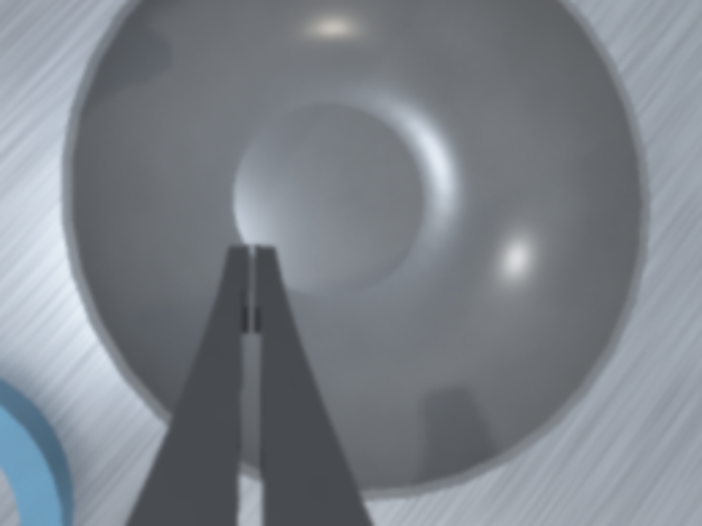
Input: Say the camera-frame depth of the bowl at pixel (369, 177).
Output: 24.3 centimeters
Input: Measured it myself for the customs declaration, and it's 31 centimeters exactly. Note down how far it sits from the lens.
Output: 31 centimeters
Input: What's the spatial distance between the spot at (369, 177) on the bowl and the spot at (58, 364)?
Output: 16.5 centimeters
